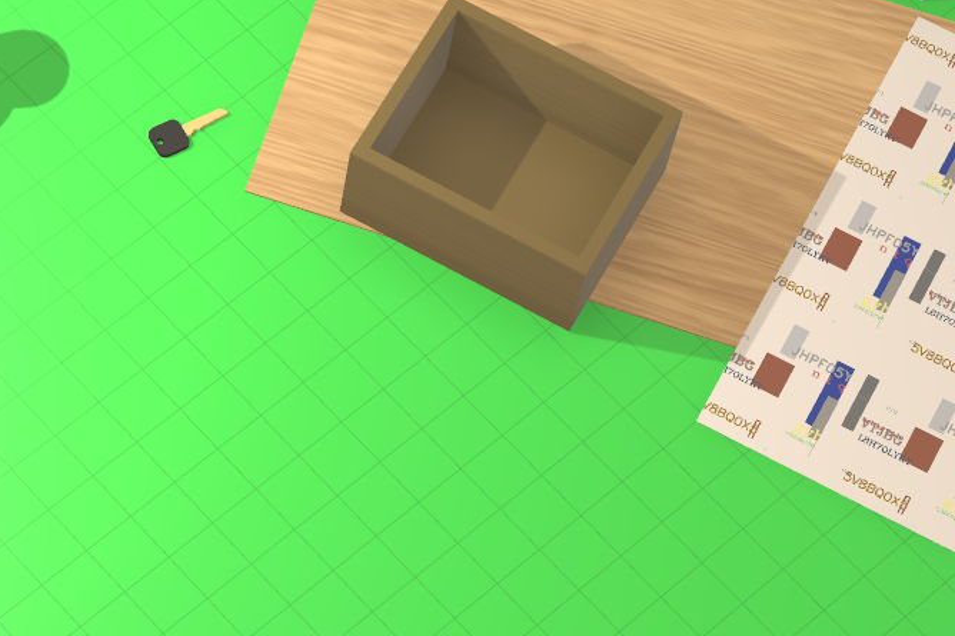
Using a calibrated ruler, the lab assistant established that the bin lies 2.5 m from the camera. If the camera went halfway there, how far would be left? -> It works out to 1.25 m.
